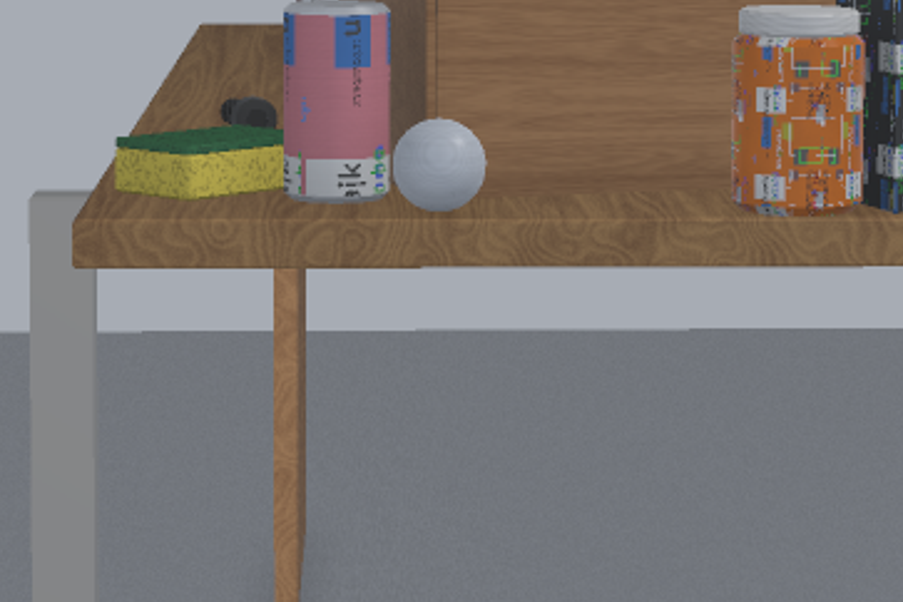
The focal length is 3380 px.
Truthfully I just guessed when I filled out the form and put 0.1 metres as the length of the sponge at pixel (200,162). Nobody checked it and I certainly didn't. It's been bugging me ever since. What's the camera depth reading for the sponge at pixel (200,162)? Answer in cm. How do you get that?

Actual size: about 10.4 cm
Endpoints: (116, 173), (282, 155)
Apparent size = sqrt((282 - 116)^2 + (173 - 155)^2) = 167 px
Depth = focal length * actual size / apparent size = 3380 * 10.4 / 167 = 210.5 cm
